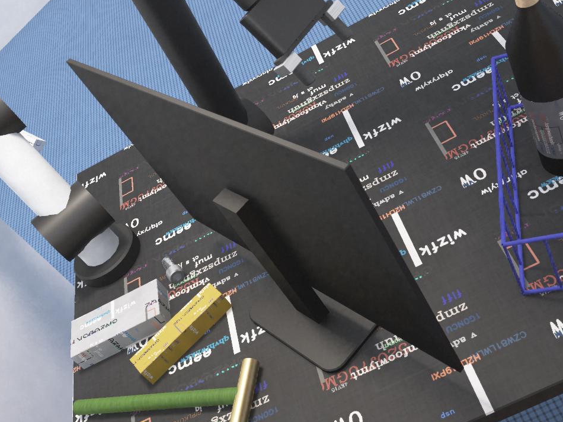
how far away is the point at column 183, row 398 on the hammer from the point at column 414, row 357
14 inches
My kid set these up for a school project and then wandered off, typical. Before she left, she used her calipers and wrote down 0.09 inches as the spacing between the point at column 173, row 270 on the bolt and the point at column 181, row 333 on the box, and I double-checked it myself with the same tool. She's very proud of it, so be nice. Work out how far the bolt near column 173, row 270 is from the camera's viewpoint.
53 inches
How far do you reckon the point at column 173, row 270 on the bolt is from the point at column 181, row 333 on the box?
I think there's been a mix-up: it looks like 6 inches, not 0.09 inches.
